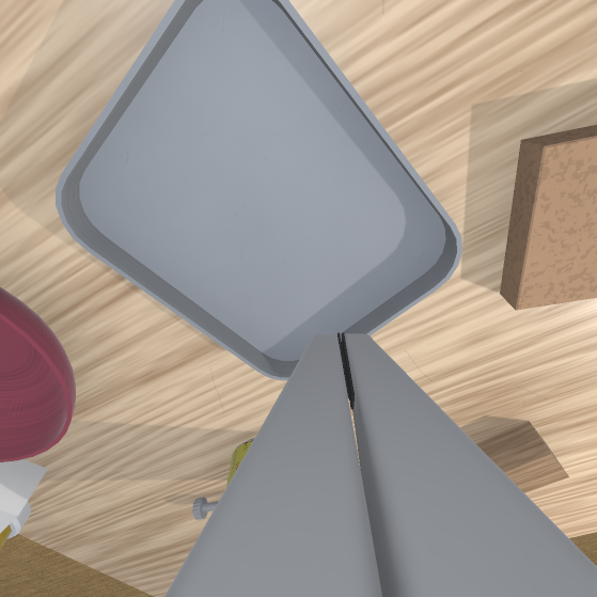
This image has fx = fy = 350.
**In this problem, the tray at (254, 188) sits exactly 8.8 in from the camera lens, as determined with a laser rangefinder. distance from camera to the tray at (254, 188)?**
8.8 in from the camera.

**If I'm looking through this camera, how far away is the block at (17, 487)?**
That's 14.4 in.

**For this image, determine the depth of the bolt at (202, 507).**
That's 16.4 in.

